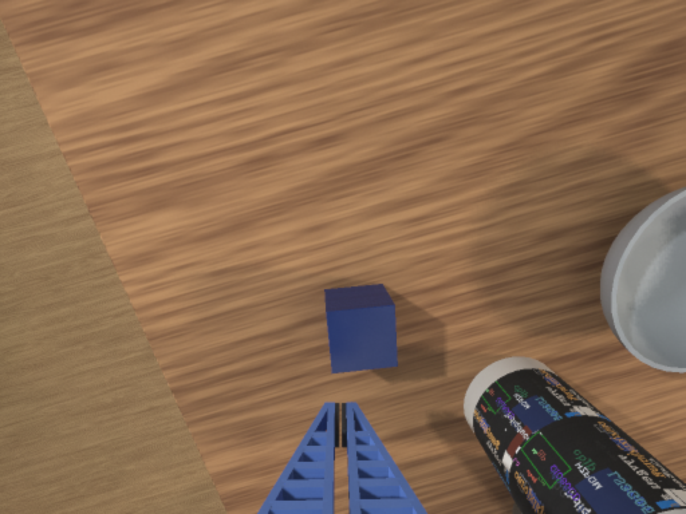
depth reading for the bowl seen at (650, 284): 9 inches
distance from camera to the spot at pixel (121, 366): 43.3 inches
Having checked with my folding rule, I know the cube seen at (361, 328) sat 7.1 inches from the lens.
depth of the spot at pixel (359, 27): 7.1 inches
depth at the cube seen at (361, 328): 7.1 inches
